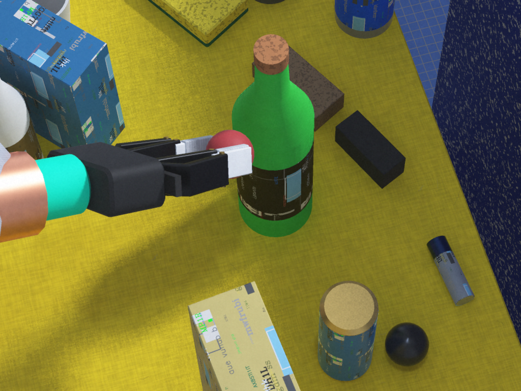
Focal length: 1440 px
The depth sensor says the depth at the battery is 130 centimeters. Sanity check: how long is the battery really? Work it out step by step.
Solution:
Distance ~ 130.0 cm (your figure)
Endpoints: (434, 237), (466, 303)
Span in the image = sqrt((466 - 434)**2 + (303 - 237)**2) = 73 px
Real span = distance * span in the image / focal length = 130.0 * 73 / 1440 = 6.6 cm
